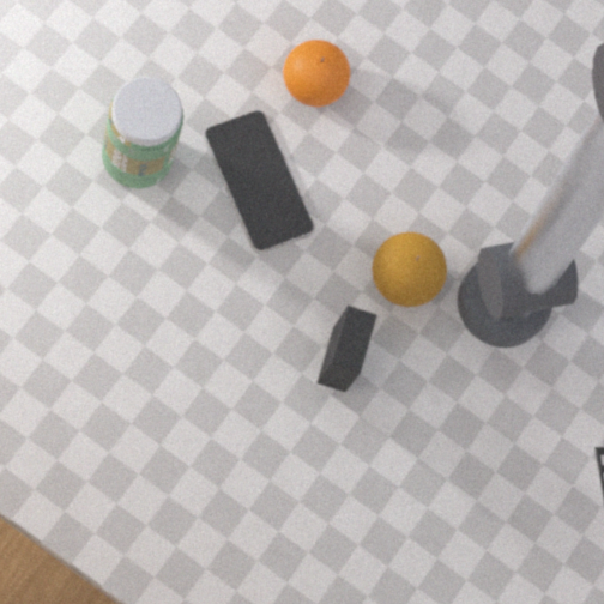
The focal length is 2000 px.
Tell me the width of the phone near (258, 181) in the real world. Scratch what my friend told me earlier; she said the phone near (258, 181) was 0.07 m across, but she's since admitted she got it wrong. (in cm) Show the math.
Depth: about 215.1 cm
Opposite edges: (227, 195), (289, 167)
Apparent span = sqrt((289 - 227)^2 + (195 - 167)^2) = 68 px
Real span = depth * apparent span / focal length = 215.1 * 68 / 2000 = 7.3 cm
